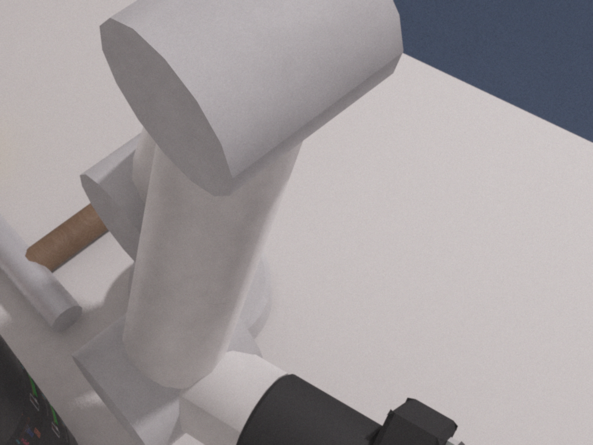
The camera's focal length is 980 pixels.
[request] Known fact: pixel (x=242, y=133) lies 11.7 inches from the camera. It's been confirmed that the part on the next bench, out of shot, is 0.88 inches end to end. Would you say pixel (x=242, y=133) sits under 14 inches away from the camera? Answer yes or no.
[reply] yes
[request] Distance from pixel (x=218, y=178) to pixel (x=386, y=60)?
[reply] 2.7 inches
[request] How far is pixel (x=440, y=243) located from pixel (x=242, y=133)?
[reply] 15 inches
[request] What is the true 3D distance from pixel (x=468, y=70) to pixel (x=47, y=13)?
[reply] 38 inches
